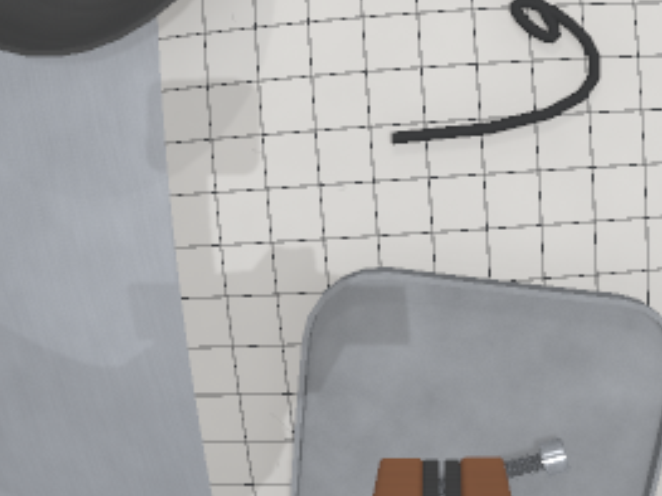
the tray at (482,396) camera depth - 37.1 centimetres
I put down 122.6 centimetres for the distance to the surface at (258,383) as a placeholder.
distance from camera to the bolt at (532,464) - 36 centimetres
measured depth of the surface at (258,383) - 39 centimetres
